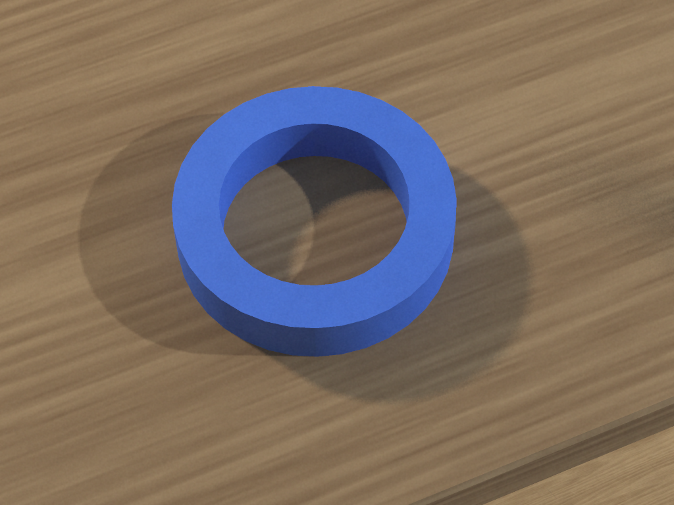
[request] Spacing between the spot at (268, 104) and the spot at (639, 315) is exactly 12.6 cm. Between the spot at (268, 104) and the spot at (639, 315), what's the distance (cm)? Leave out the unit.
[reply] 12.6
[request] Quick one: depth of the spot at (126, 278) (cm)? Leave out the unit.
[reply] 52.6
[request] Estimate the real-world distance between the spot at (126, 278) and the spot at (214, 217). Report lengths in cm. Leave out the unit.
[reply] 3.4
